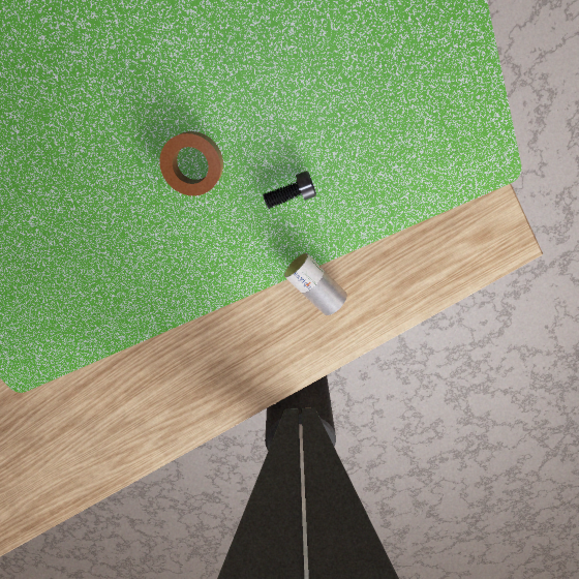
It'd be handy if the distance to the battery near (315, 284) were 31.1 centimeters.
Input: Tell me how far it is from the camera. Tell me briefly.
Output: Somewhere near 40.7 centimeters.
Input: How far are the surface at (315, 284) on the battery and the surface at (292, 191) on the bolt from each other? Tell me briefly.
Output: They're about 9.2 centimeters apart.
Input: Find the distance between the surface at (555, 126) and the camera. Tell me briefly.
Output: It's roughly 119.9 centimeters from the lens.
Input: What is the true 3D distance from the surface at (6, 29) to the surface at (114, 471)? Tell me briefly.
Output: Approximately 51.8 centimeters.
